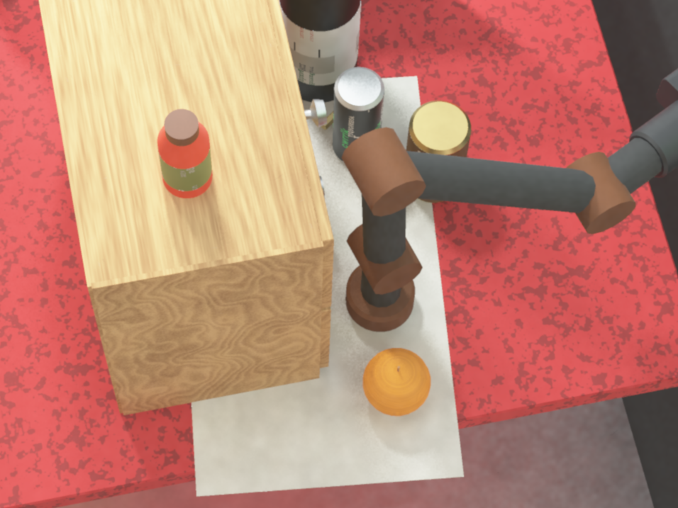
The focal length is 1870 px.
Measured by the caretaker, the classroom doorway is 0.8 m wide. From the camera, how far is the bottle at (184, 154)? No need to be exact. 1.6 m
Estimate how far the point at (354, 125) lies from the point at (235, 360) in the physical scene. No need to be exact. 0.3 m
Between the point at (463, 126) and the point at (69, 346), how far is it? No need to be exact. 0.5 m
